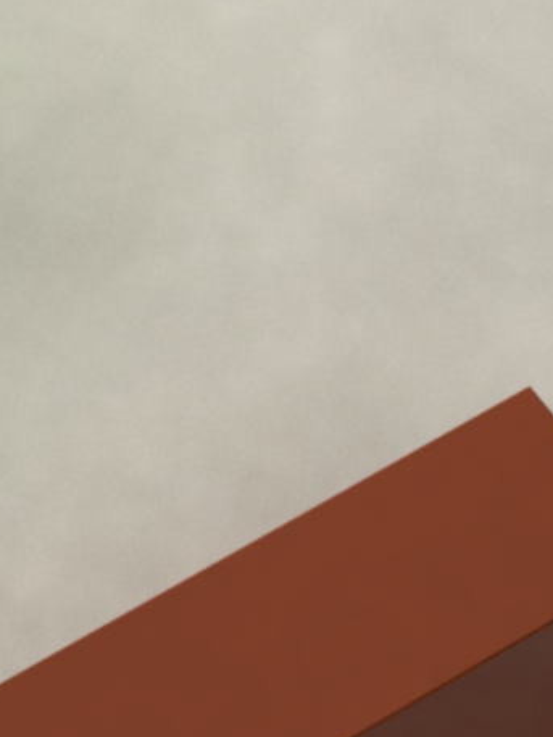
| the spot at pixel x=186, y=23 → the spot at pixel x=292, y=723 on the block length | 199 mm |
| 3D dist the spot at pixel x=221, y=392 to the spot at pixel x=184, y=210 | 43 mm |
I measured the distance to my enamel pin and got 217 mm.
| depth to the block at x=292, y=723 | 707 mm |
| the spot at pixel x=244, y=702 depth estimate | 710 mm |
